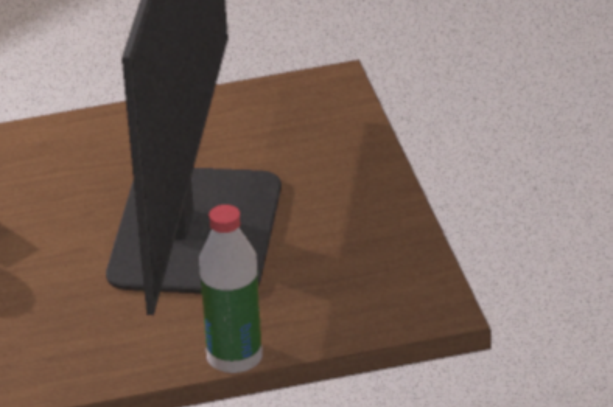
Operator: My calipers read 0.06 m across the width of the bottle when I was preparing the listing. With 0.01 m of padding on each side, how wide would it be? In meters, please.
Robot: 0.08 m.
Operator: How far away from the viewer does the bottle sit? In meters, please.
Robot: 2.91 m.
